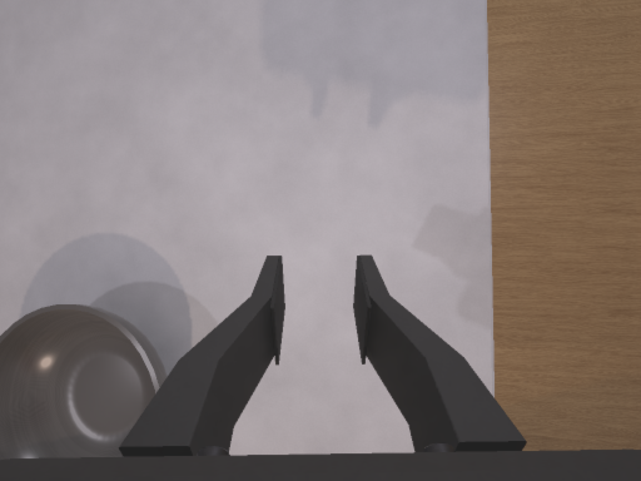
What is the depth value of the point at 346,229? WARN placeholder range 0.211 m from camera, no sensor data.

0.206 m.

